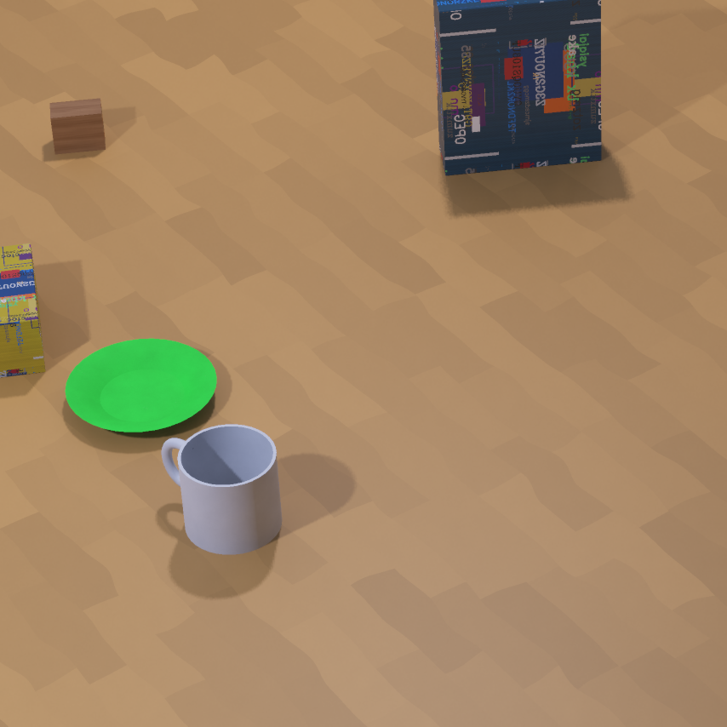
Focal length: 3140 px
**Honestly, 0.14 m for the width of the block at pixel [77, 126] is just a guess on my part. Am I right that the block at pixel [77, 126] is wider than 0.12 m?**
Nope

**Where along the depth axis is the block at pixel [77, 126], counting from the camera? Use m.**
3.42 m

